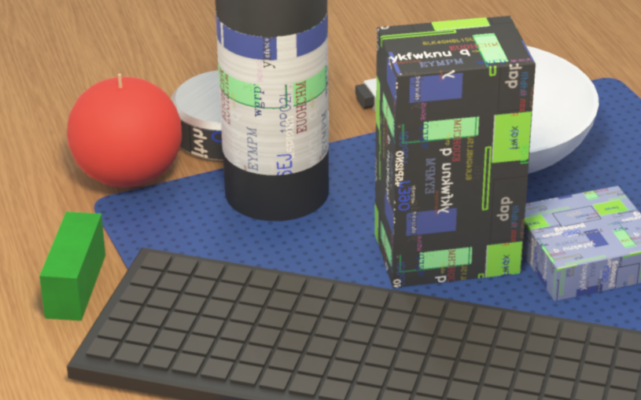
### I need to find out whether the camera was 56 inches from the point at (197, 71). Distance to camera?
55.4 inches

